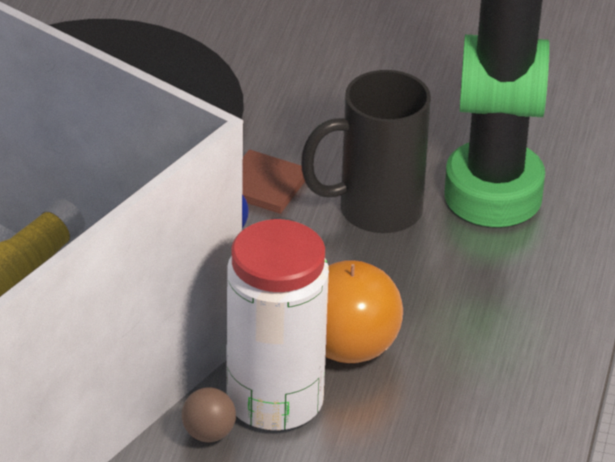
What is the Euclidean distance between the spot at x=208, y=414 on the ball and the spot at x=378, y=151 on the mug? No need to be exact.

Approx. 28 centimetres

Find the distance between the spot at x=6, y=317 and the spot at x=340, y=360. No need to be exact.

Approx. 35 centimetres

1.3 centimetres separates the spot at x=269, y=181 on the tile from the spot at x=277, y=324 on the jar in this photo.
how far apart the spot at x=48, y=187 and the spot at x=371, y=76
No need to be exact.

Approx. 27 centimetres

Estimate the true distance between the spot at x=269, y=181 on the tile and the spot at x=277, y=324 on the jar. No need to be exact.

It looks closer to 31 centimetres, so I'd double-check that 1.3 centimetres.

